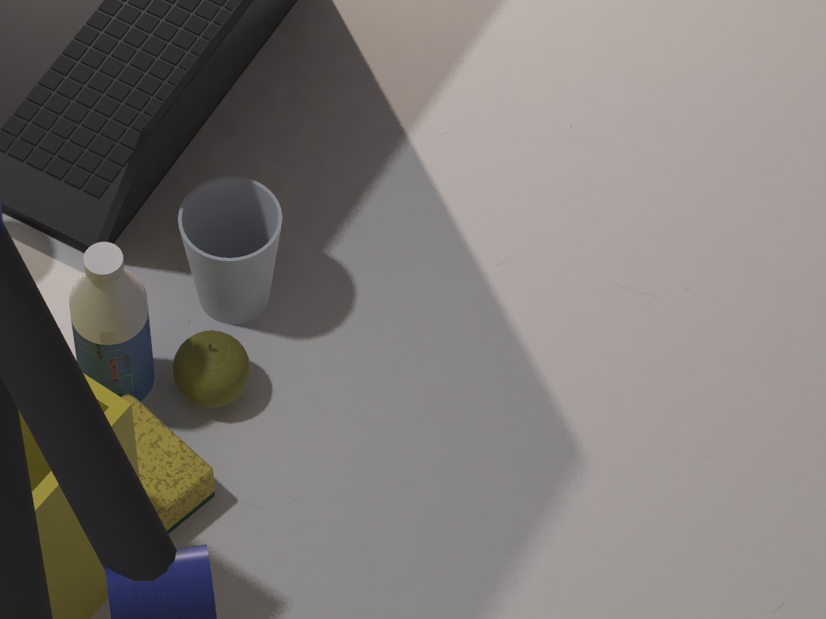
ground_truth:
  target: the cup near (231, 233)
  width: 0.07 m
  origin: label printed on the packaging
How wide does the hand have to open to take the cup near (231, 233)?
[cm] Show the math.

Physical span ~ 7.0 cm (from the question)
So the width is 7.0 cm.
